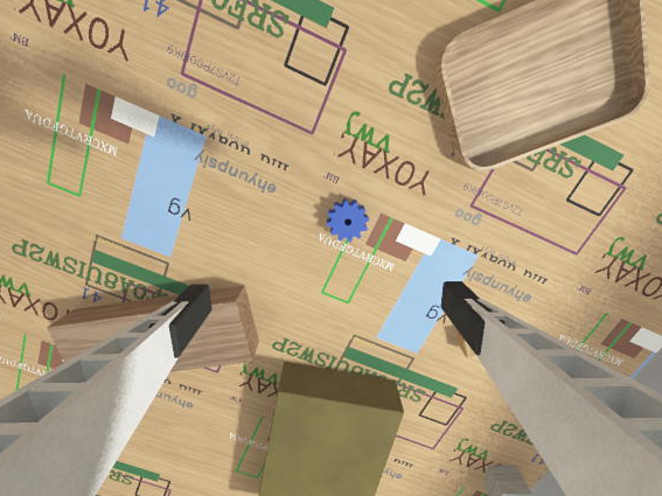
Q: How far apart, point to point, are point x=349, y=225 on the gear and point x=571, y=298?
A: 8.9 inches
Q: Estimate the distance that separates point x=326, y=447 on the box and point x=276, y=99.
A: 12.6 inches
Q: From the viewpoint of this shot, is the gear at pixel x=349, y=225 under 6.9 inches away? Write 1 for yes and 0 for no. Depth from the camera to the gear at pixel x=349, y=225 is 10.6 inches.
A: 0
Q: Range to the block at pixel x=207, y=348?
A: 11.3 inches
